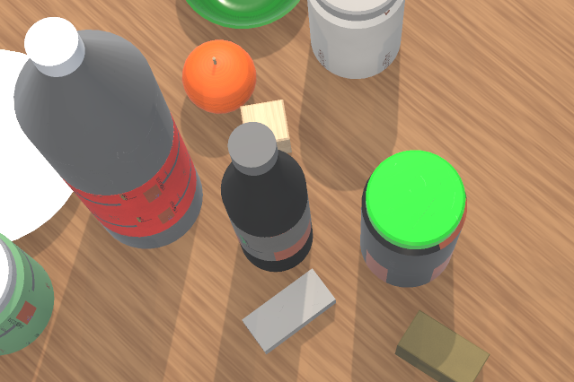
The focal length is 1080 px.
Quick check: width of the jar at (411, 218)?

0.074 metres

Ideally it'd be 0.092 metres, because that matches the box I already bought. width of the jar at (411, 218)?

0.074 metres

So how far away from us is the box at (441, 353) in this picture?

0.807 metres

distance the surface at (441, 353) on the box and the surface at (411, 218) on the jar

0.122 metres

